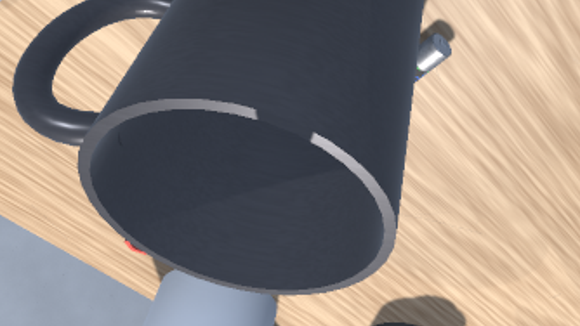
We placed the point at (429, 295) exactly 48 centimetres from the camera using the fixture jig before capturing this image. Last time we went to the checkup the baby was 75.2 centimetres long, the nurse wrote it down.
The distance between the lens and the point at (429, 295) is 48 centimetres.
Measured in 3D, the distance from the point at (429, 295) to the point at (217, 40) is 36.5 centimetres.
